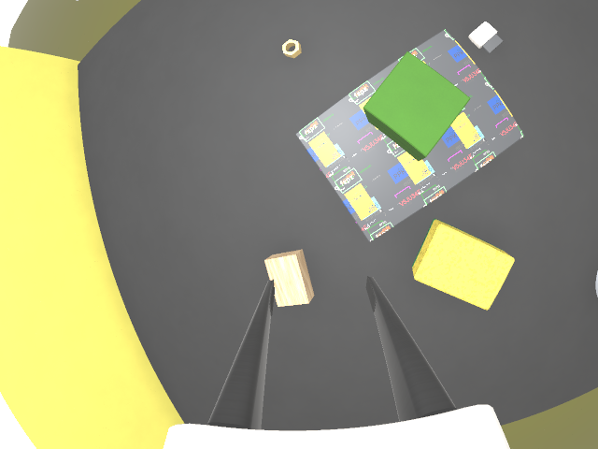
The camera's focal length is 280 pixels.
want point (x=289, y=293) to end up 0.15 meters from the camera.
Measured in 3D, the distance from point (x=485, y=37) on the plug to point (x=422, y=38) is 0.072 meters.
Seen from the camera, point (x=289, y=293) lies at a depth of 0.318 meters.
